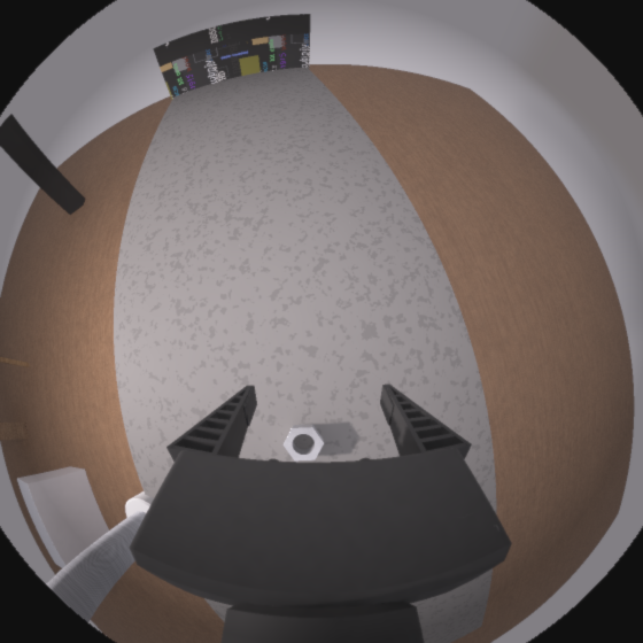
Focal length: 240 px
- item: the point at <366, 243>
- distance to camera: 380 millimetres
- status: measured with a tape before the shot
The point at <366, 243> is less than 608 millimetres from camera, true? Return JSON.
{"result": true}
